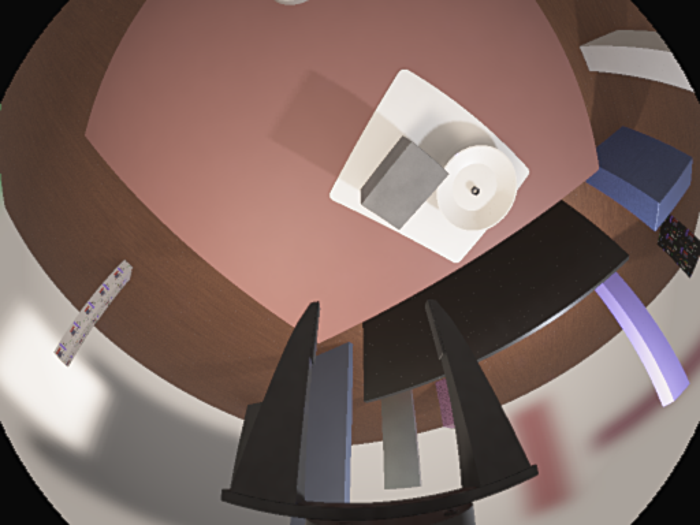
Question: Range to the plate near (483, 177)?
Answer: 38.7 cm

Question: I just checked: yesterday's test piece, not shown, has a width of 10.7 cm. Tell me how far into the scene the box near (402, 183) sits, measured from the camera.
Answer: 33.8 cm

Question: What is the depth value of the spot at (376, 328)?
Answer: 93.1 cm

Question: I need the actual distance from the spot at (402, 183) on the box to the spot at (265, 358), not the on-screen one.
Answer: 204.2 cm

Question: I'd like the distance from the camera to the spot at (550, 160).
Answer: 34.9 cm

